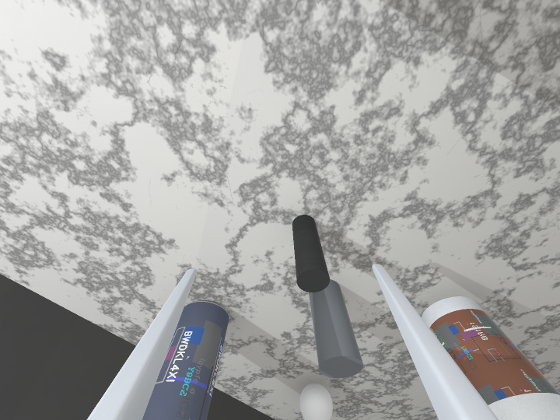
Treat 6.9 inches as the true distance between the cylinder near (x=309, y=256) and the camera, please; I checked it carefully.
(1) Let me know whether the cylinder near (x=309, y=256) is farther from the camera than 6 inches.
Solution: yes
